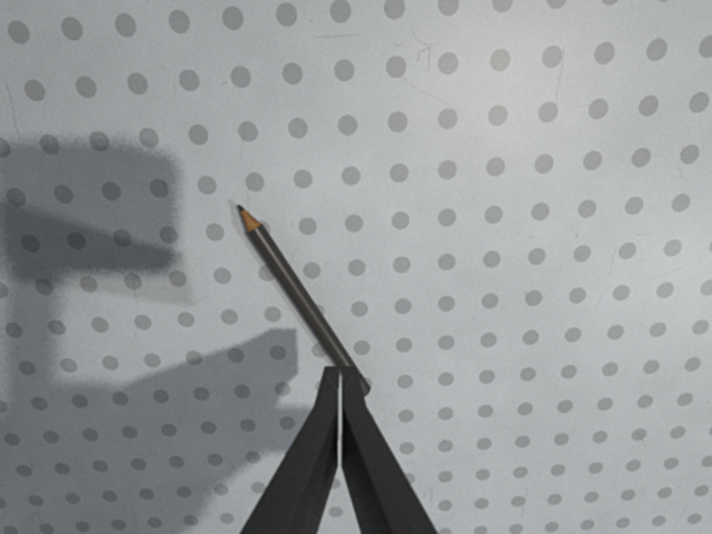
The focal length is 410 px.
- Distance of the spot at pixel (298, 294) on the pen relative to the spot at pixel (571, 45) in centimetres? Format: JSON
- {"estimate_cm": 13.7}
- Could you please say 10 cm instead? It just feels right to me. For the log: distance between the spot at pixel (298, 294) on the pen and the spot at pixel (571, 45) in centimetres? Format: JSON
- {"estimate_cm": 13.7}
